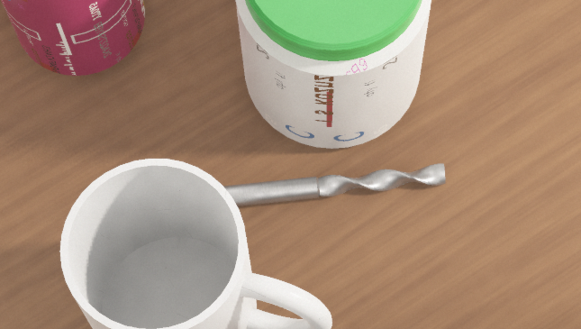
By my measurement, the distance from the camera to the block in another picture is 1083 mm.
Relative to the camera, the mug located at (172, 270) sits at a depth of 684 mm.
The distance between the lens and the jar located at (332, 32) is 605 mm.
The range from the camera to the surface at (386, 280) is 685 mm.
